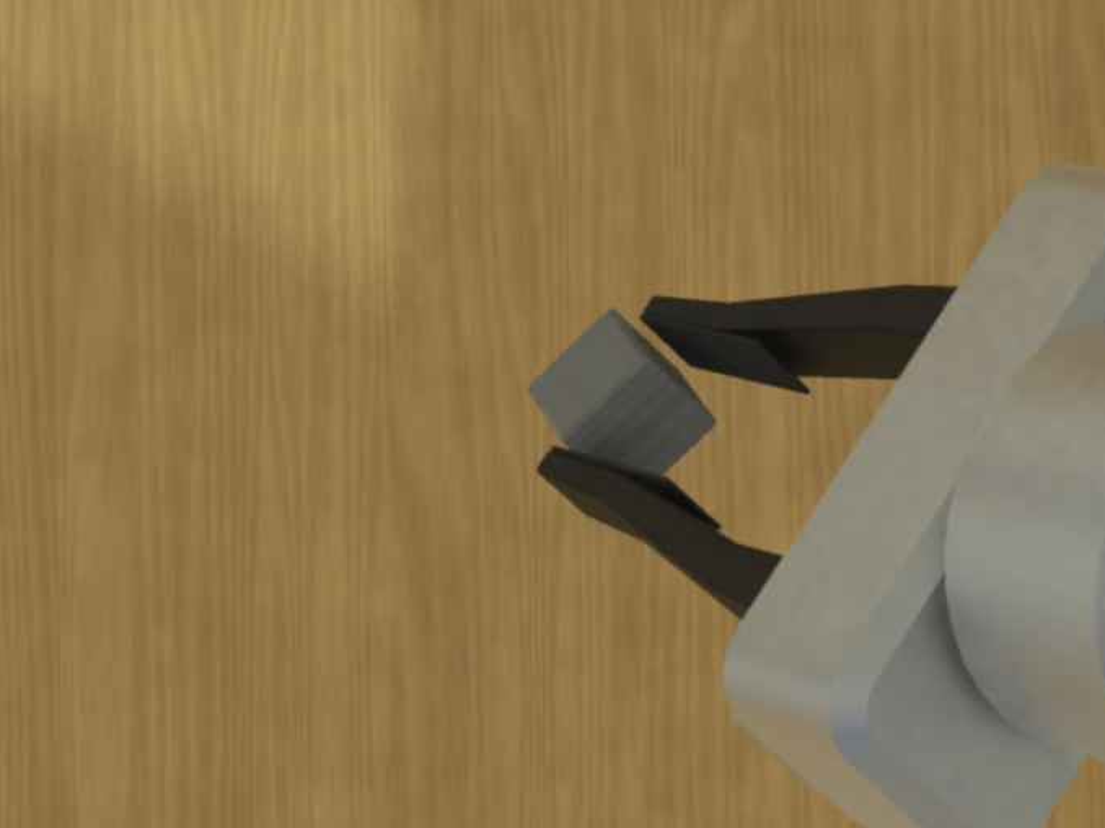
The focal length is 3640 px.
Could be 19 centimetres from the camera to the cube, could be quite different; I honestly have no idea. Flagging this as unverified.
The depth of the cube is 71.1 centimetres.
